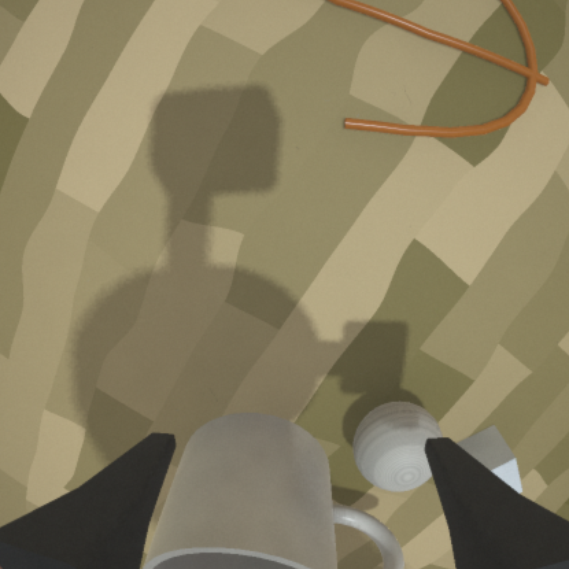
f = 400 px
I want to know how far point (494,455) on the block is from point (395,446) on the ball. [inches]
About 2.4 inches
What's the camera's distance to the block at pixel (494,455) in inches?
About 6.1 inches
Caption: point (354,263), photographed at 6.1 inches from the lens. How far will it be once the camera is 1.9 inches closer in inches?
4.2 inches
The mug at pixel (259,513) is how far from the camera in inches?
About 4.7 inches
